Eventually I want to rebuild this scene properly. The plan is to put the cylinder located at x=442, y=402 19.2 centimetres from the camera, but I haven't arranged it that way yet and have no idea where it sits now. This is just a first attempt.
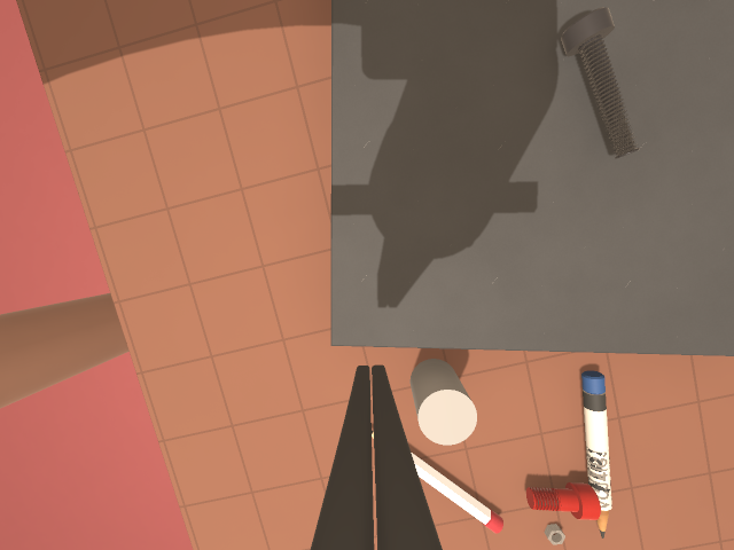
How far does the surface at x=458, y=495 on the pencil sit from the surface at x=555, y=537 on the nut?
7.3 centimetres.

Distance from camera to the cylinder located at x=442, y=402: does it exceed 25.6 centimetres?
No.

